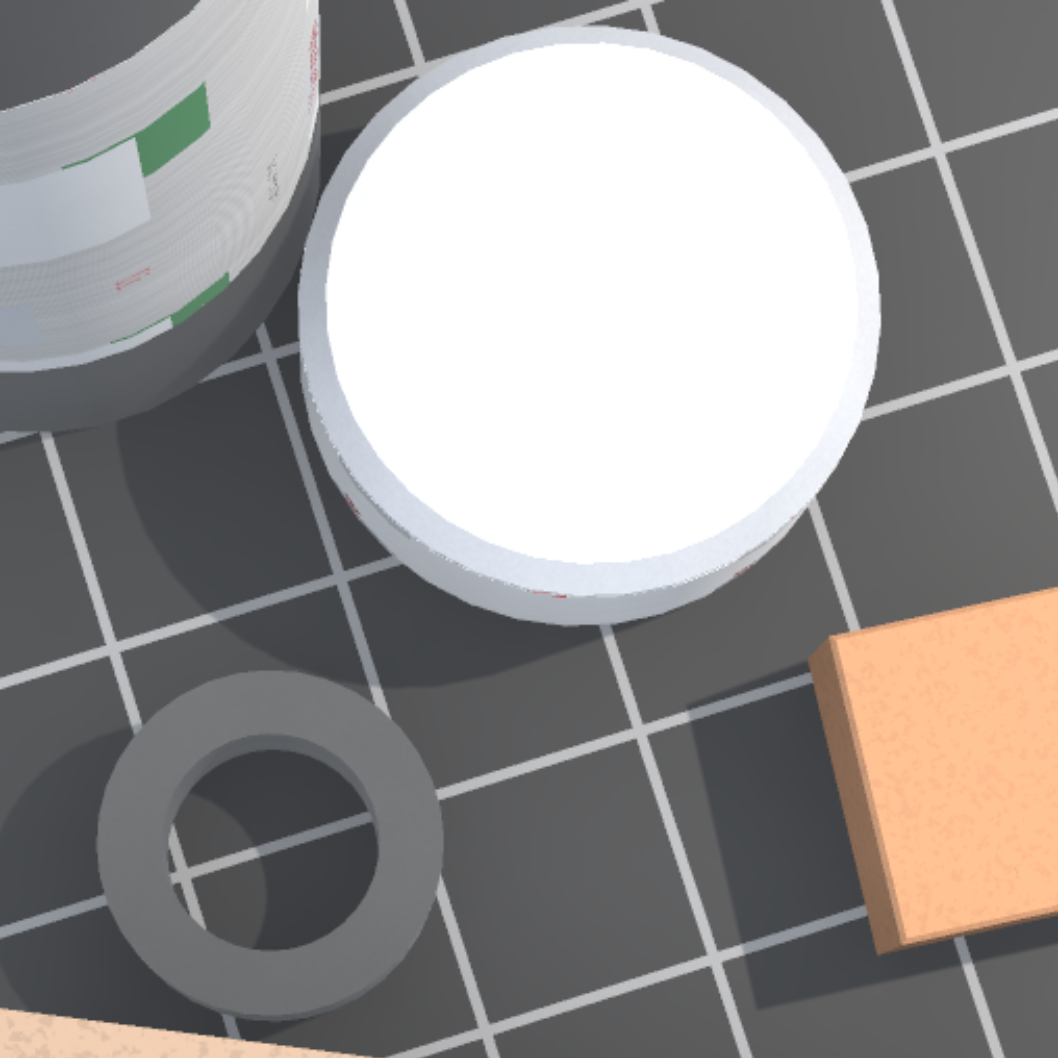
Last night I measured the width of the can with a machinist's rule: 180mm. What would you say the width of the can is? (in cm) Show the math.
True size ≈ 18.0 cm (given)
So the width is 18.0 cm.
